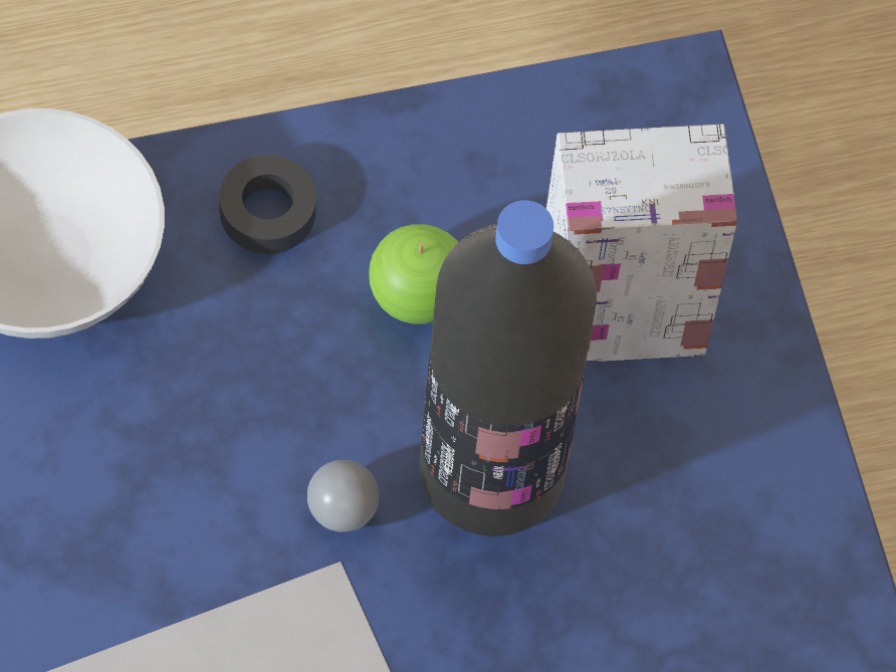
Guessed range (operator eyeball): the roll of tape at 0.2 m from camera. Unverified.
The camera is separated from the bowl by 2.4 m.
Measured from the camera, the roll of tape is 2.4 m away.
